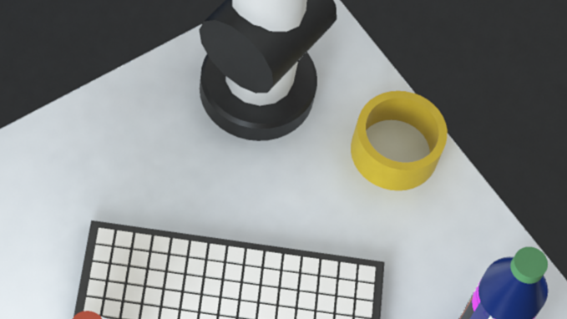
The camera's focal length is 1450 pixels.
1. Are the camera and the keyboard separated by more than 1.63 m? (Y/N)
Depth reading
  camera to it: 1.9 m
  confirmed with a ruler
Y
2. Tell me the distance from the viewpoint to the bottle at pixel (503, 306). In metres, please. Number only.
1.74
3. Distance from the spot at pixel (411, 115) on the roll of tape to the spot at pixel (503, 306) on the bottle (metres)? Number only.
0.38
